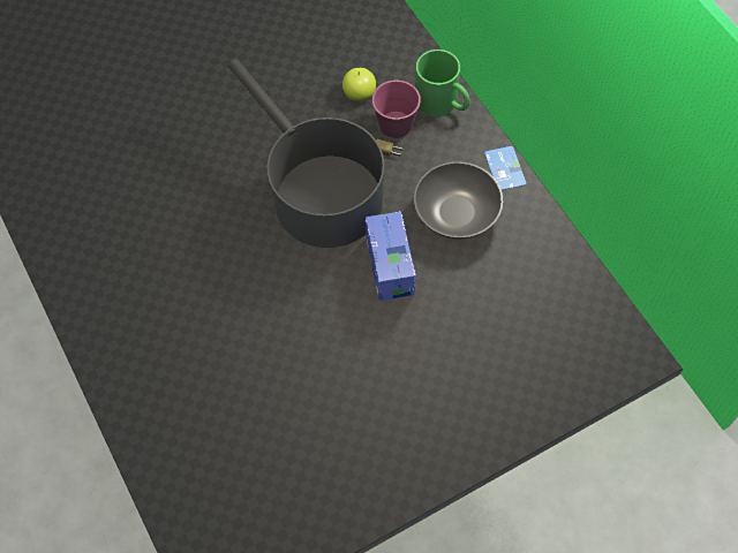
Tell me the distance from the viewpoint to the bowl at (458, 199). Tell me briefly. The bowl at (458, 199) has a depth from the camera of 1.93 meters.
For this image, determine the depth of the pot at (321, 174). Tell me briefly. The pot at (321, 174) has a depth from the camera of 1.96 meters.
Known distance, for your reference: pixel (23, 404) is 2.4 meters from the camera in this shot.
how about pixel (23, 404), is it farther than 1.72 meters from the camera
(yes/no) yes
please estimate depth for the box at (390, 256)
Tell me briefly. The box at (390, 256) sits 1.7 meters from the camera.
